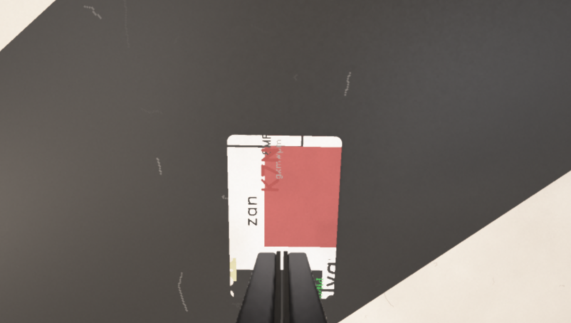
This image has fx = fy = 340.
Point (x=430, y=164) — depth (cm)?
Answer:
Approximately 16.2 centimeters.
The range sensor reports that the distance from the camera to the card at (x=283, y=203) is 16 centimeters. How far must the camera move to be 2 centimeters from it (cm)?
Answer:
14 centimeters.
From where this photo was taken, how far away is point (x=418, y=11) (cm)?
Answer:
Approximately 14.3 centimeters.
